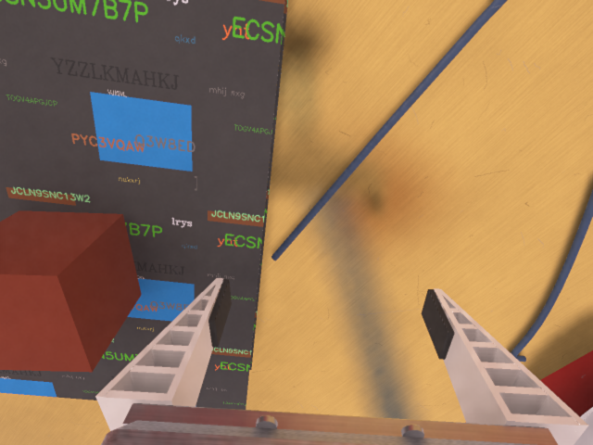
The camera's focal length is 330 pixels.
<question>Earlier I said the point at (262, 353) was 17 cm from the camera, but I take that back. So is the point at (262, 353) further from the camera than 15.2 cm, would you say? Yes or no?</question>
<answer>Yes</answer>
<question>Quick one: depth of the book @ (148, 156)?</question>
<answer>12.2 cm</answer>
